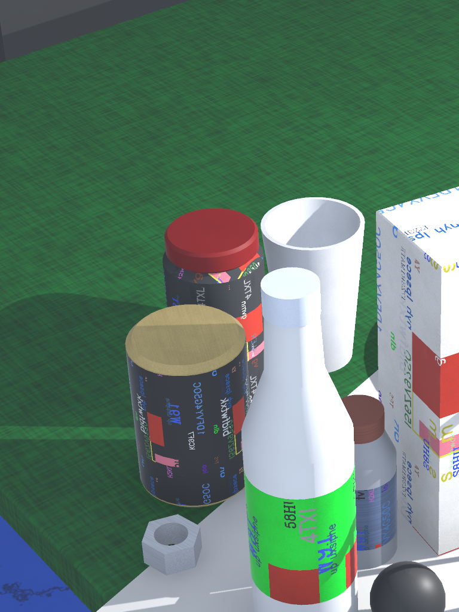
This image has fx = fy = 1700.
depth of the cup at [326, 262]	1.124 m.
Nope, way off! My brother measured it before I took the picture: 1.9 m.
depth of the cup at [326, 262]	1.9 m.
